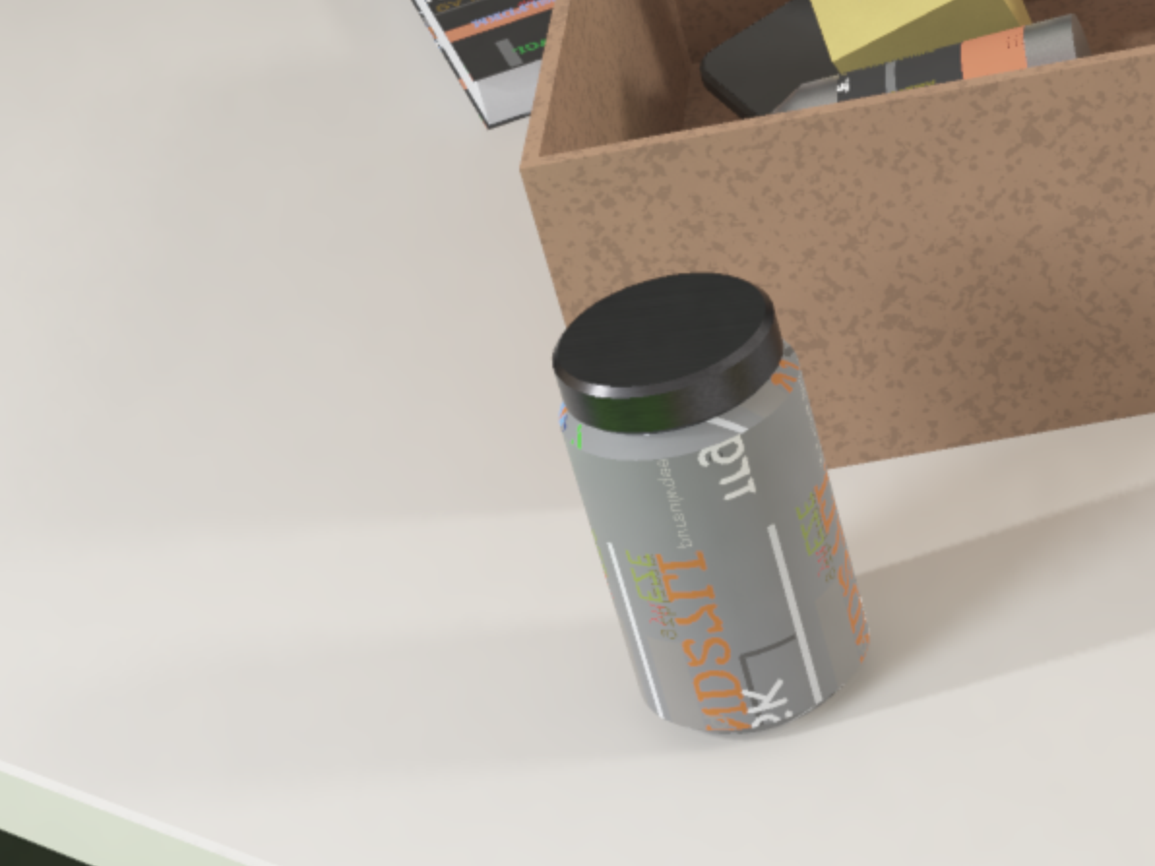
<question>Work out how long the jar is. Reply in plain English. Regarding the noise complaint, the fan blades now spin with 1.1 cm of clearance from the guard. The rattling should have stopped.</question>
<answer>The longest visible dimension of the jar is 12.7 cm.</answer>
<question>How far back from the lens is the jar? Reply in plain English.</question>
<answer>The jar sits 100.3 cm from the camera.</answer>
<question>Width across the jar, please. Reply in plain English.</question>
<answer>The span of the jar from edge to edge is 6.5 cm.</answer>
